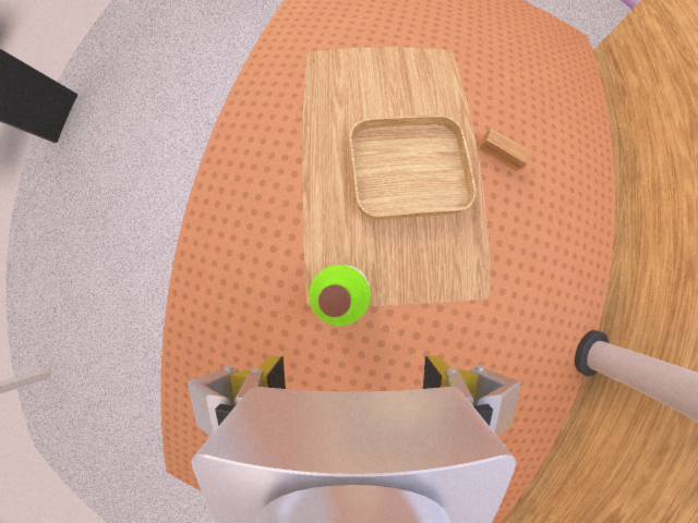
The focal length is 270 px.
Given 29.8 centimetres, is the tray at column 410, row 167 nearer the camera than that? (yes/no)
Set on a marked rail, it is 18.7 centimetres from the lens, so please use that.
Yes.
